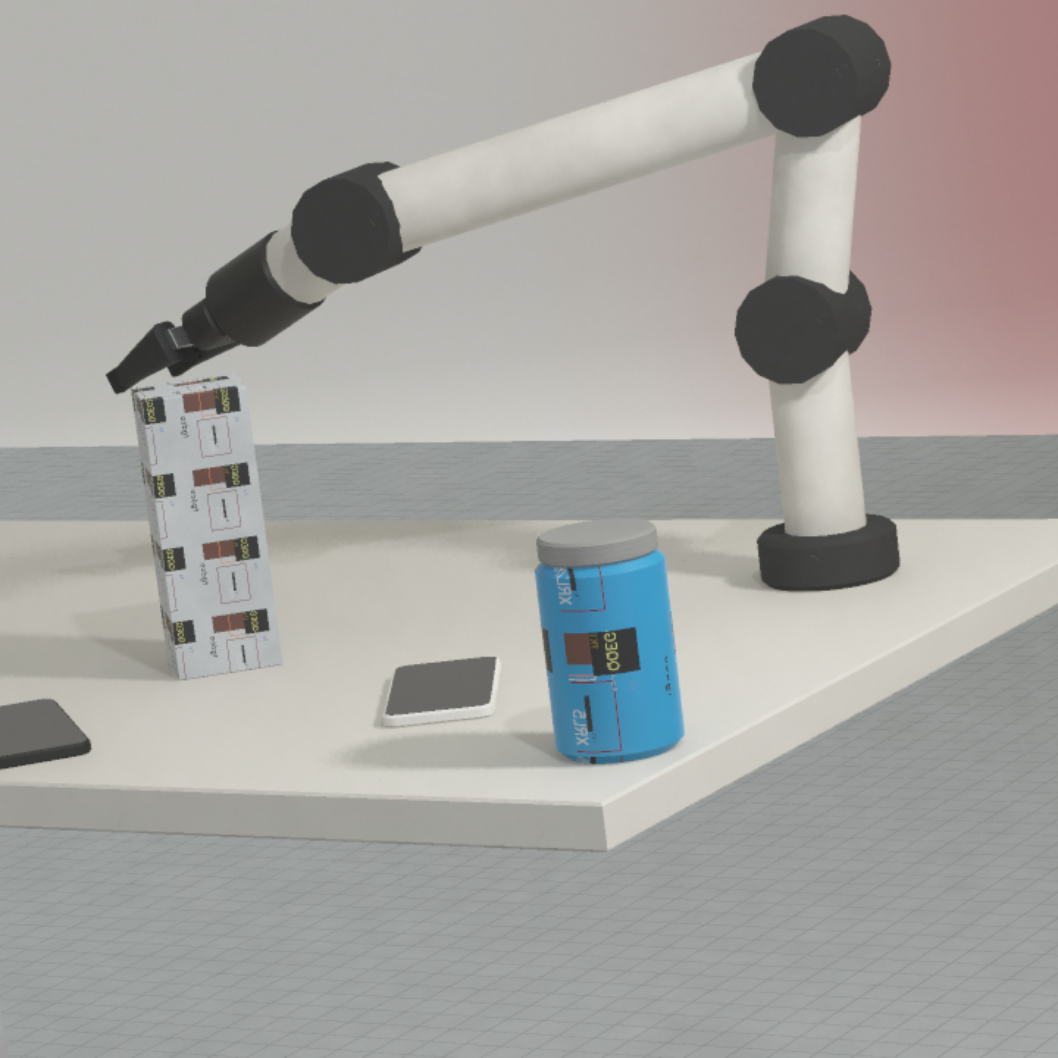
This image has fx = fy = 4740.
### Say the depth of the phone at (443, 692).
Estimated at 9.9 feet.

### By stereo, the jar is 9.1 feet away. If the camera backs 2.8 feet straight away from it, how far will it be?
Going by the figure you gave, it's 11.9 feet.

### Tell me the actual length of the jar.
0.5 feet.

